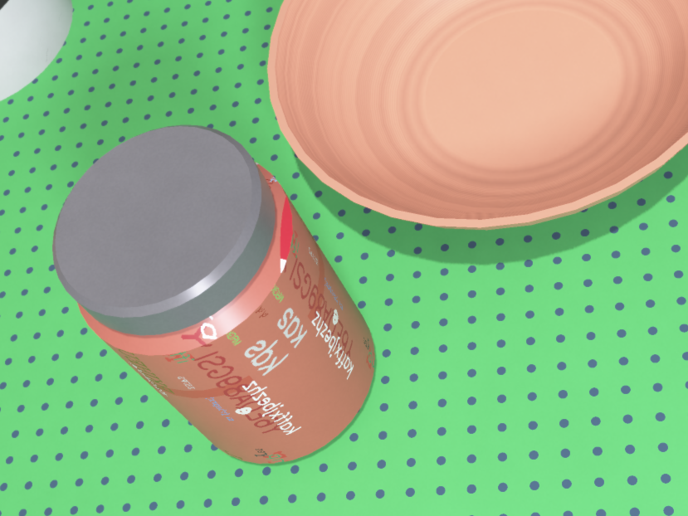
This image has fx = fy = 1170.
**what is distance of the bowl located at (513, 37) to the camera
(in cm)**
47 cm

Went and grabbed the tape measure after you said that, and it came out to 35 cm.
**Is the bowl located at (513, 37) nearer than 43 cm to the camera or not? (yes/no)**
yes

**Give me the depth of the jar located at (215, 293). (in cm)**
24 cm

